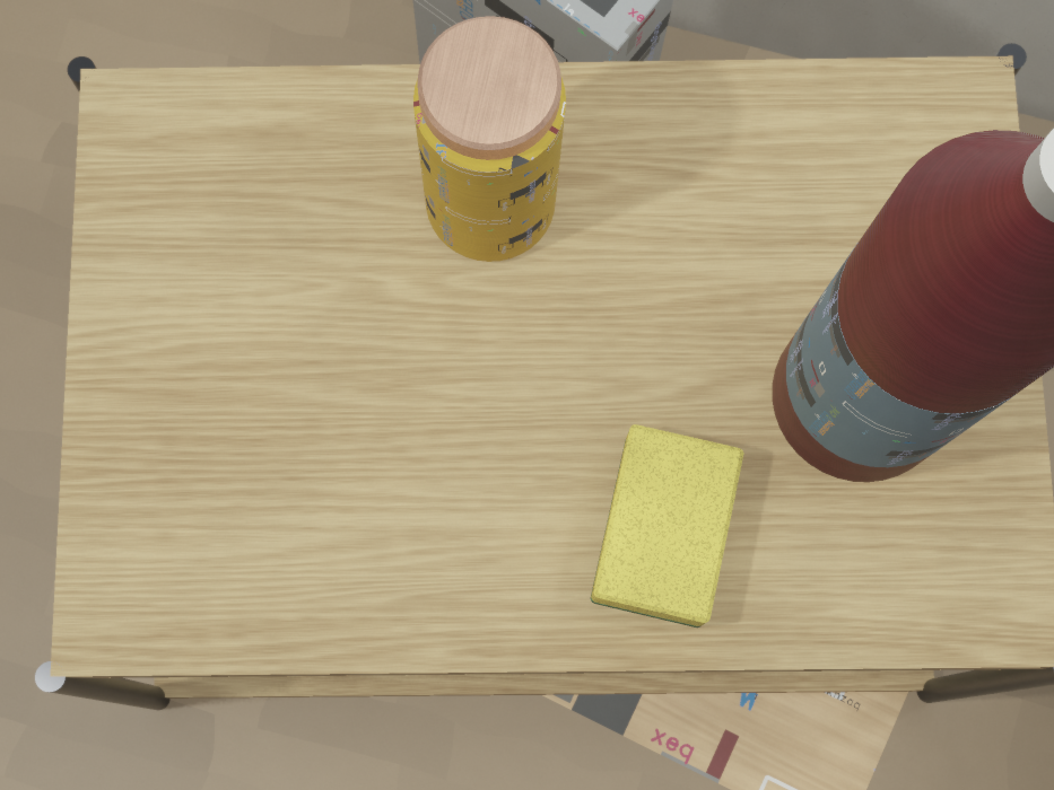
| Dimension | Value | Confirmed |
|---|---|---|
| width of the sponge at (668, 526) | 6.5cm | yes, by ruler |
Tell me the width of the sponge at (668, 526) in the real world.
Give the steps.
True span = 6.5 cm (from the question)
There's nothing to calculate: the width is 6.5 cm.
